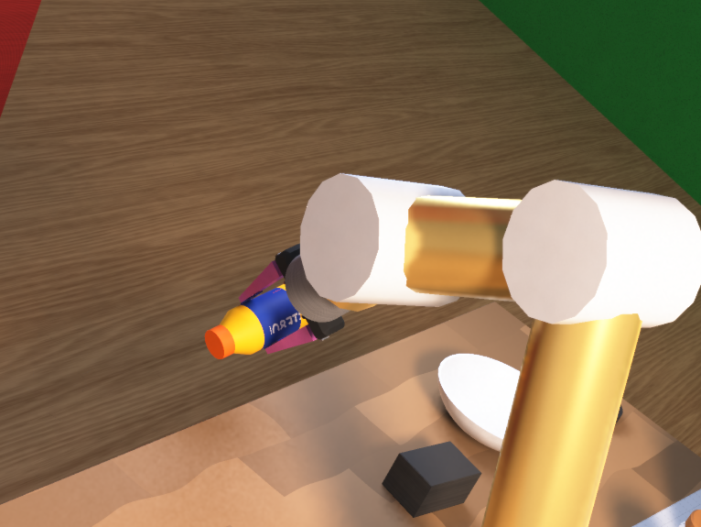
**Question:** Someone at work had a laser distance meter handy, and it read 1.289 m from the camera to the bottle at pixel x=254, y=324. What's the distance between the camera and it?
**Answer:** 1.289 m.

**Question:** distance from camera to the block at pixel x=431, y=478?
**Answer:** ~1.3 m.

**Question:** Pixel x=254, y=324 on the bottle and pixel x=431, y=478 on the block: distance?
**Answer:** ~0.219 m.

